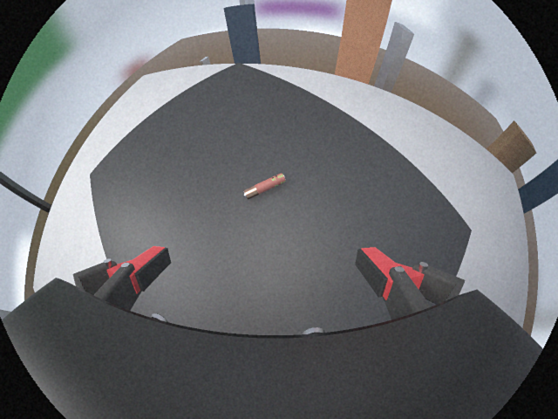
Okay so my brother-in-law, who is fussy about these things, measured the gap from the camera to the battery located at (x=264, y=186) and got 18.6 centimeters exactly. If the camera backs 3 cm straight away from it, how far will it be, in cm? 21.6 cm
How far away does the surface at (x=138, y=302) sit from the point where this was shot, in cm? around 15.1 cm
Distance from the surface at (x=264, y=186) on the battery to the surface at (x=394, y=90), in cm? around 267.9 cm
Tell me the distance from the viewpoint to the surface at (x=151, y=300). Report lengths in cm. around 15.3 cm
